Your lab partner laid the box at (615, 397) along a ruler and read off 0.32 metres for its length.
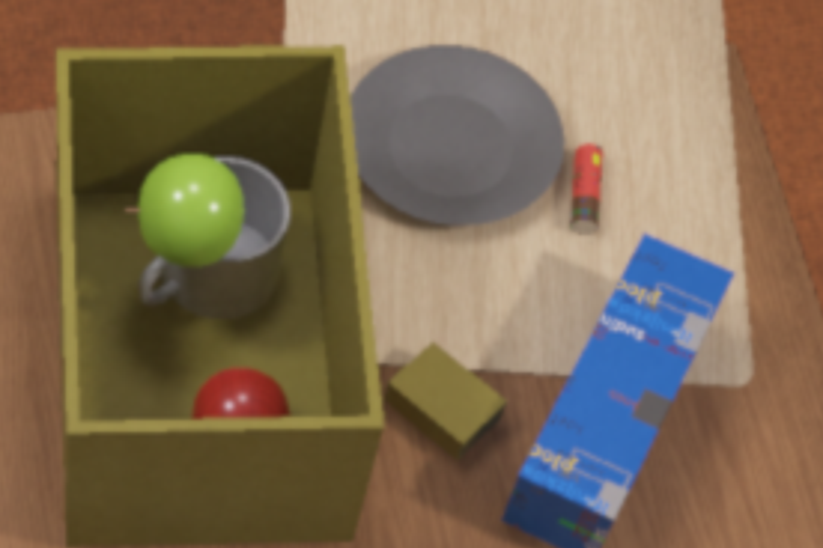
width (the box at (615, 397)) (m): 0.1
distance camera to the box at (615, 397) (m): 2.18
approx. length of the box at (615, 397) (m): 0.32
